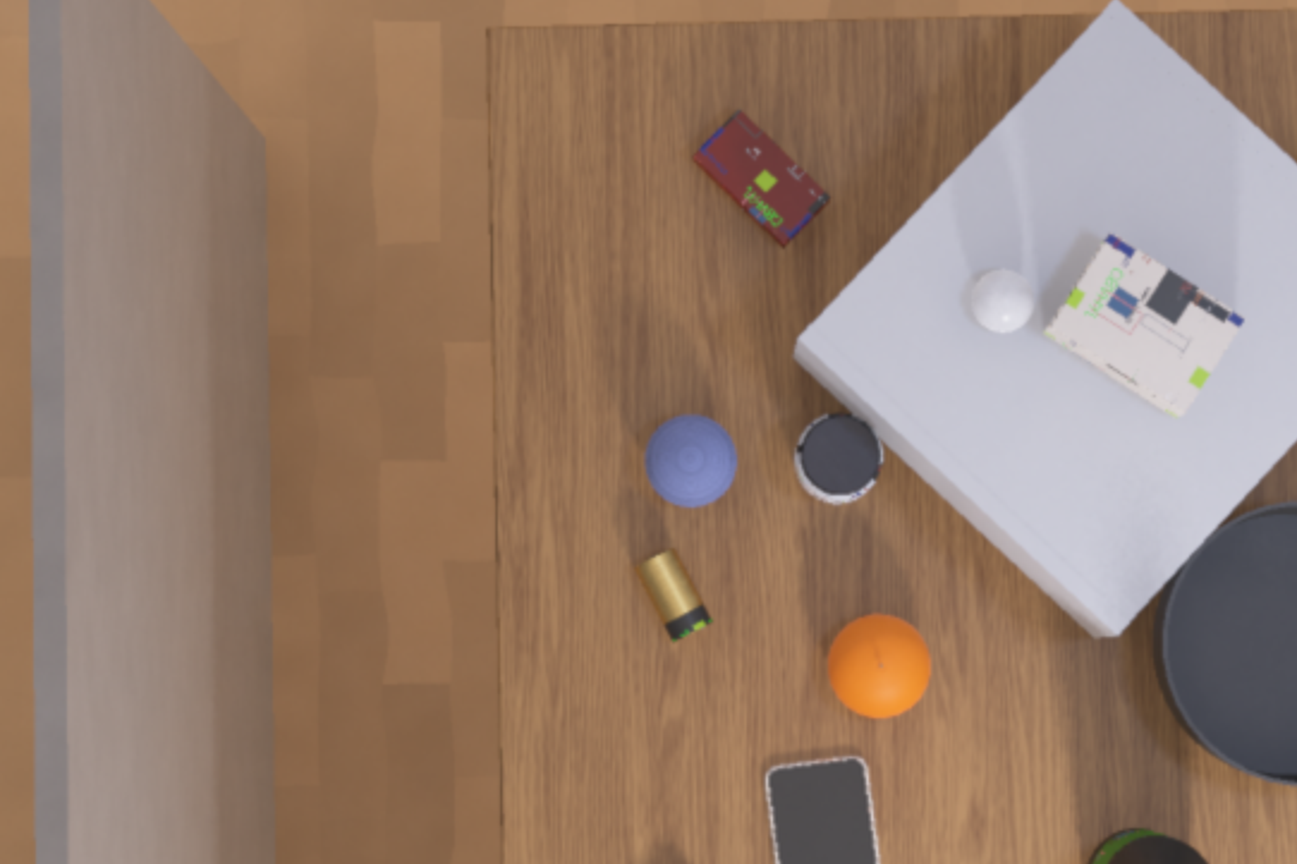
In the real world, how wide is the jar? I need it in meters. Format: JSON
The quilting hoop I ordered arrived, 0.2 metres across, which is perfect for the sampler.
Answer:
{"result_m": 0.06}
